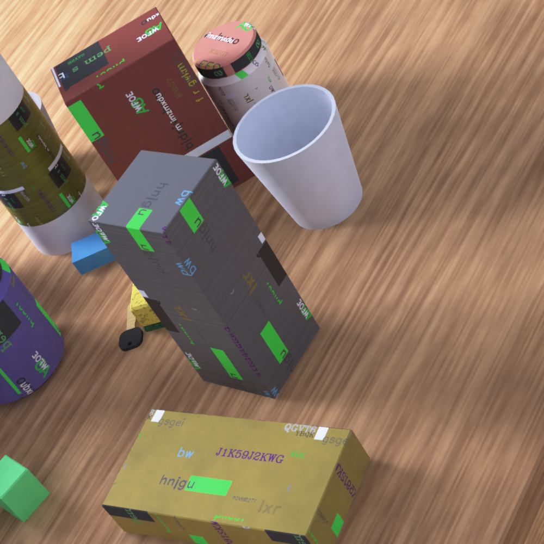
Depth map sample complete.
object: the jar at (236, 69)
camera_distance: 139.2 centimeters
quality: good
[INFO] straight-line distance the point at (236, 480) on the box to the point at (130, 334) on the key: 26.9 centimeters.
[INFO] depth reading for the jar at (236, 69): 139.2 centimeters.
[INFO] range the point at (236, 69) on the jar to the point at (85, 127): 16.2 centimeters.
